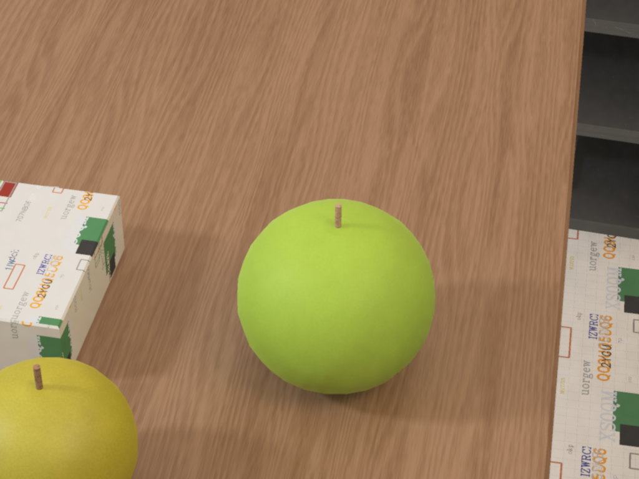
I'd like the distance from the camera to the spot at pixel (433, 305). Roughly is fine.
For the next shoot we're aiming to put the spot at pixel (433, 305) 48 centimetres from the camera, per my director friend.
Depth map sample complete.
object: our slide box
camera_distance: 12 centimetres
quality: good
approximately 62 centimetres
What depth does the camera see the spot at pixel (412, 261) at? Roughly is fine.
approximately 61 centimetres
